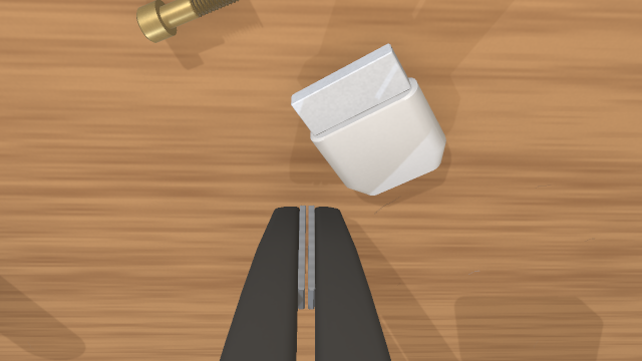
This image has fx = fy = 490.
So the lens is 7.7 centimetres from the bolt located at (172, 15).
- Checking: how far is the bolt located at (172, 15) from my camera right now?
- 7.7 centimetres
